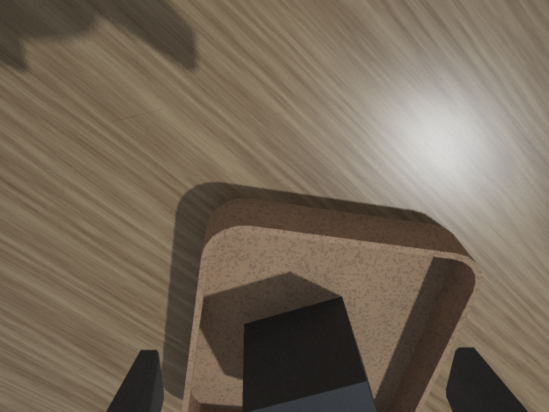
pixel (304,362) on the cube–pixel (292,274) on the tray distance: 48 millimetres
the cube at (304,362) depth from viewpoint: 222 millimetres
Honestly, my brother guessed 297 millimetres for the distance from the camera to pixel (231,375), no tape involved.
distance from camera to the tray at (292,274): 247 millimetres
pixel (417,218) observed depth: 237 millimetres
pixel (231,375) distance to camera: 281 millimetres
